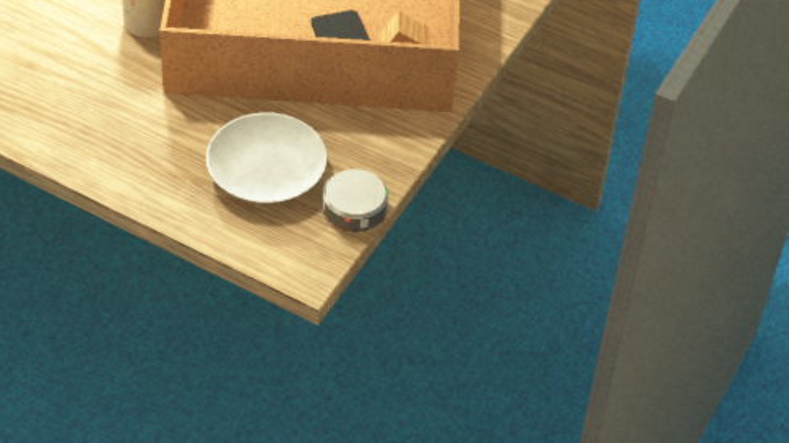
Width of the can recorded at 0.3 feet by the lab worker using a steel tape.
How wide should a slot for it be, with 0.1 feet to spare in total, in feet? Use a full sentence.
That comes to 0.4 feet.
